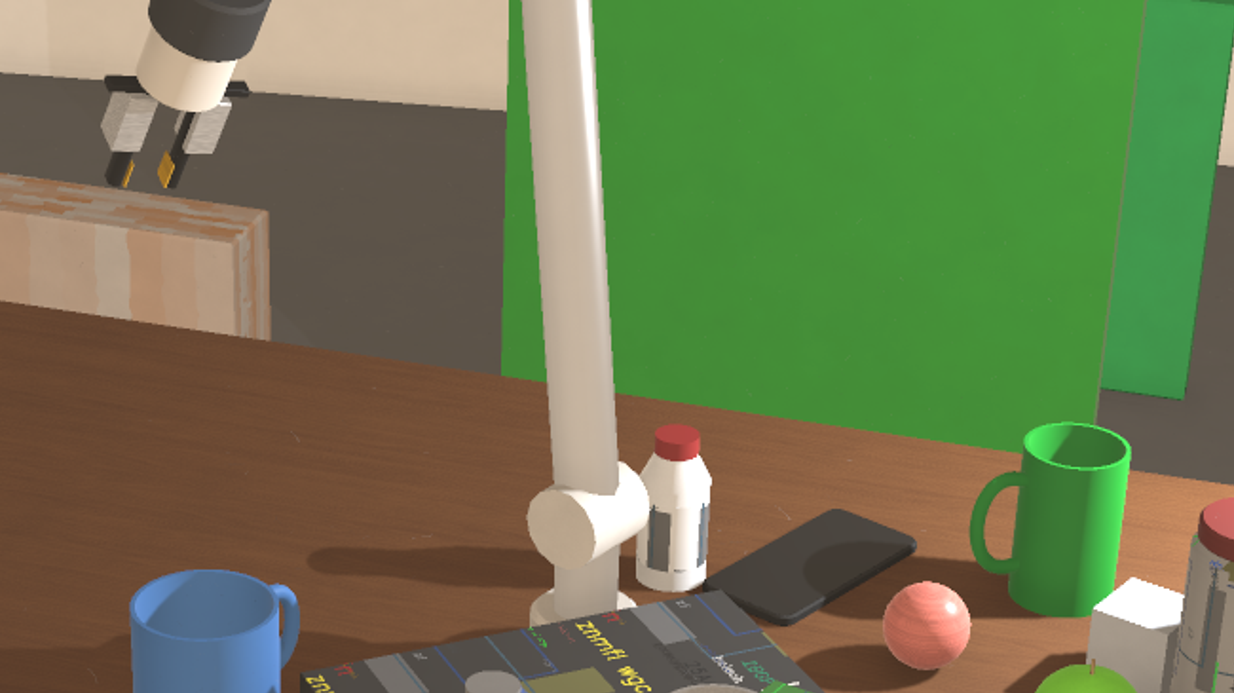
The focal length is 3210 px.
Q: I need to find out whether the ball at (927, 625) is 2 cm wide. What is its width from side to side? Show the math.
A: Distance ≈ 206.5 cm
Edges: (883, 626), (969, 626)
Size in the image = 969 − 883 = 86 px
Real size = distance × size in the image ÷ focal length = 206.5 × 86 ÷ 3210 = 5.5 cm
